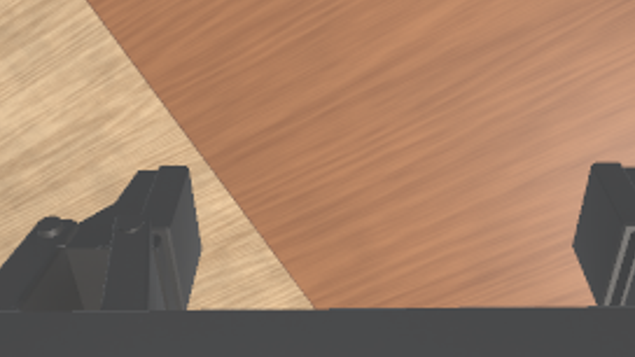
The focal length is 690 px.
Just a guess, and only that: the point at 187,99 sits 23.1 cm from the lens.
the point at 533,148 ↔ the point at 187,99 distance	14.7 cm
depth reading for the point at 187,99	29.3 cm
